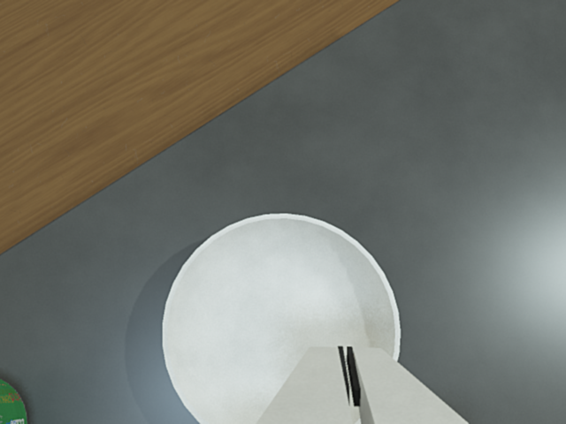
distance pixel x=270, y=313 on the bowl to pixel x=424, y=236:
12.2cm
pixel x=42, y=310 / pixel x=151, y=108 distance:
100cm
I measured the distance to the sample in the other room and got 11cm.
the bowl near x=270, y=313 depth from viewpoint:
39.2cm
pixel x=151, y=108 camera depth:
133.4cm
